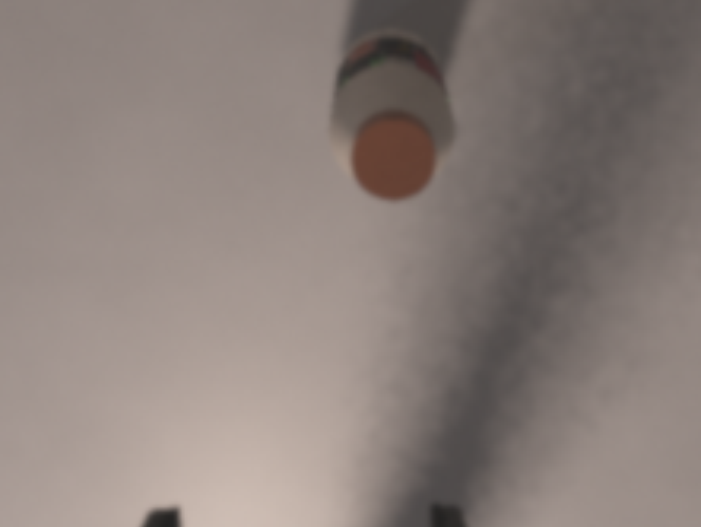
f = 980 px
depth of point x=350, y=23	16.8 inches
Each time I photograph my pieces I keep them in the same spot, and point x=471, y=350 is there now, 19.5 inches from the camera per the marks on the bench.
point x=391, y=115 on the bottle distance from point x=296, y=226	5.5 inches
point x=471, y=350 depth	19.5 inches
